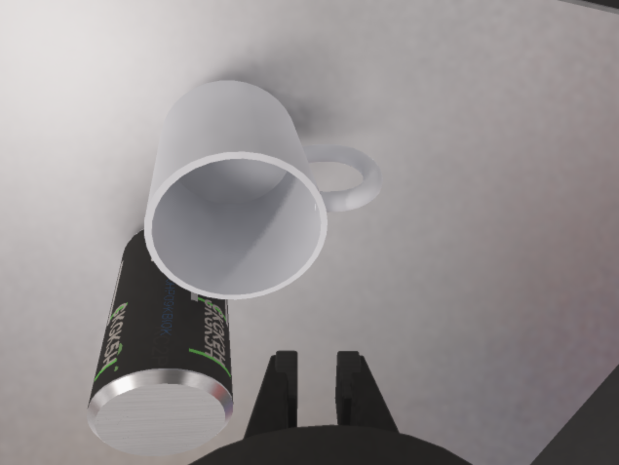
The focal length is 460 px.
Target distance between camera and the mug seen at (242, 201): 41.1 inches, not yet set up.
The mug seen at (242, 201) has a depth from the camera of 11.3 inches.
